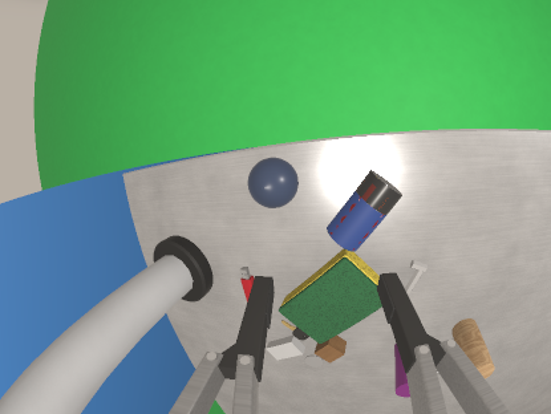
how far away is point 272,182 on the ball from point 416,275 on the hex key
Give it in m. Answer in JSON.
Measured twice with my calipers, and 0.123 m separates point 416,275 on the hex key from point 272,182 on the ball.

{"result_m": 0.123}

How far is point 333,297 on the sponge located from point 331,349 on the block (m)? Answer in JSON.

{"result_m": 0.065}

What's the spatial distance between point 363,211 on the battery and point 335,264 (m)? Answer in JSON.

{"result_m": 0.044}

